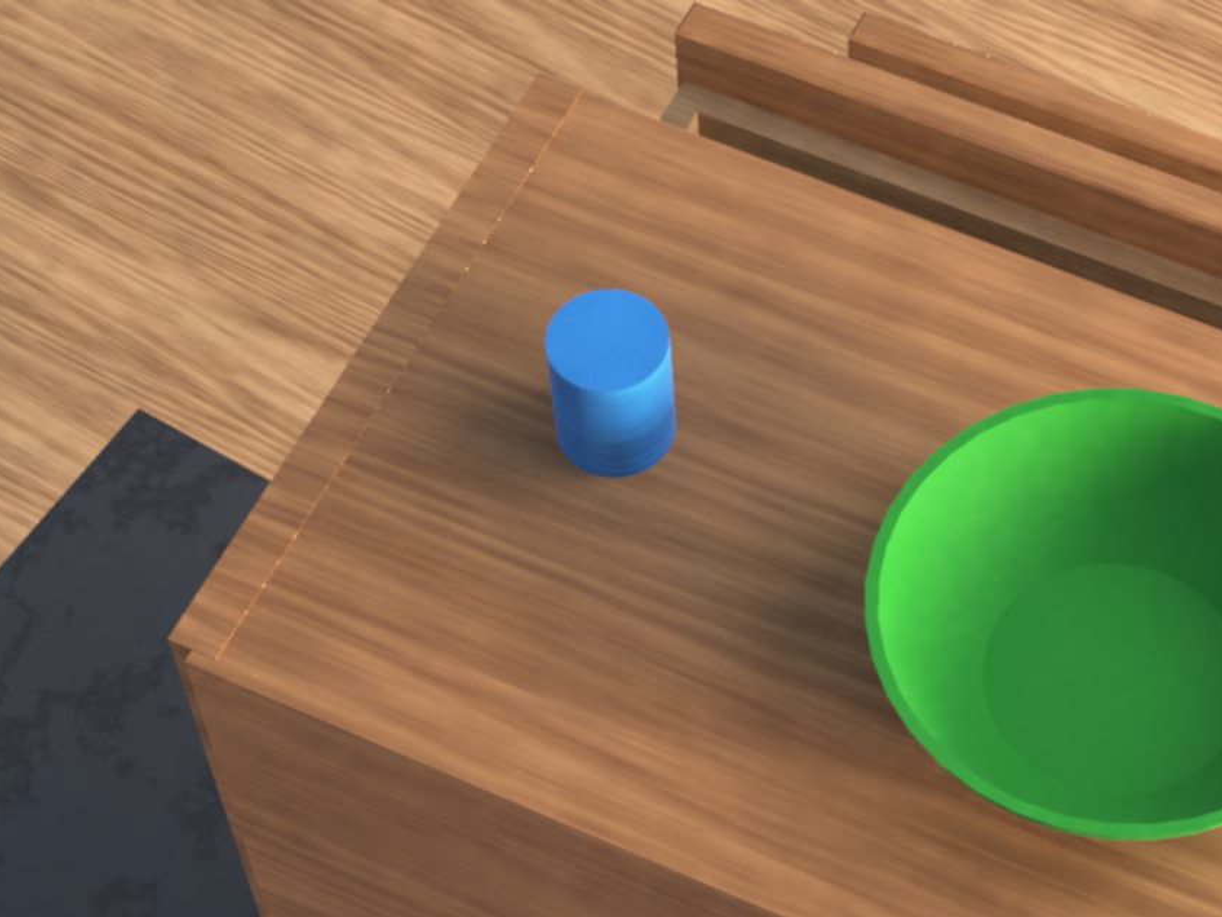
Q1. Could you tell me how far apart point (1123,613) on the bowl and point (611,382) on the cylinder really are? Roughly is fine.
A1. 13 centimeters

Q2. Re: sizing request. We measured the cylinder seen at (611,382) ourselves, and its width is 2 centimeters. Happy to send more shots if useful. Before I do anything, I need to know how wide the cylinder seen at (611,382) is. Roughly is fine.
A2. 2 centimeters

